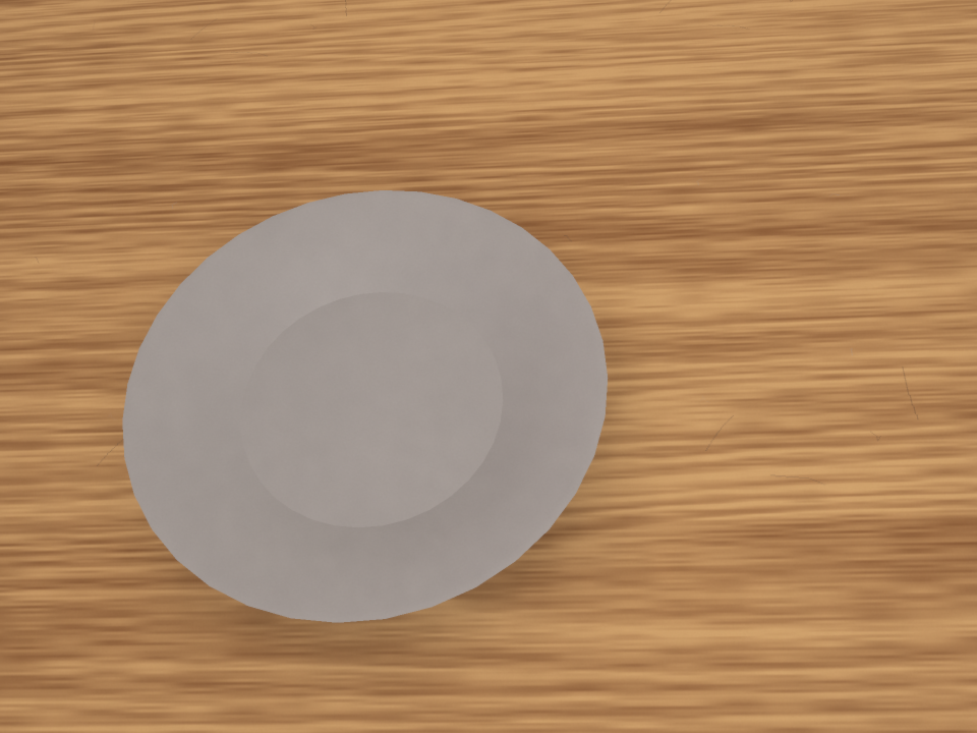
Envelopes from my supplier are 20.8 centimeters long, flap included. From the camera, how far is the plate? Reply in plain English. The plate sits about 36.8 centimeters away.
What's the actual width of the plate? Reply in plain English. It's about 16.8 centimeters across.
